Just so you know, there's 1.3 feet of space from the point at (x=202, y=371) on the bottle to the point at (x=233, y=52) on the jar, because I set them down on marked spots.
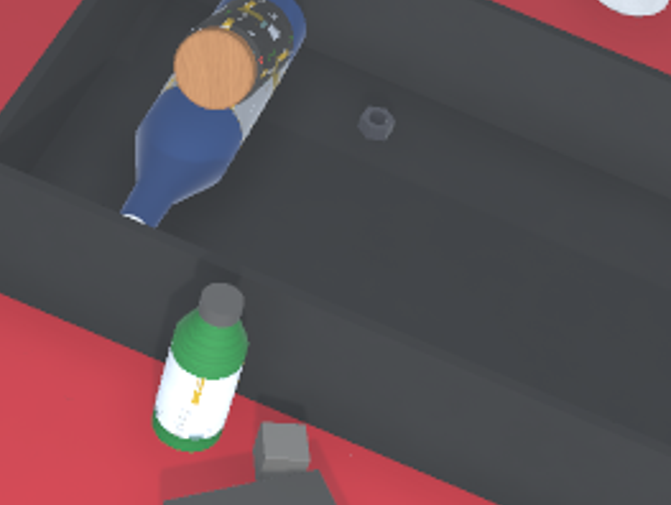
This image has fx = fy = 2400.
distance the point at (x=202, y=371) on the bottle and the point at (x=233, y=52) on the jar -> 1.3 feet.
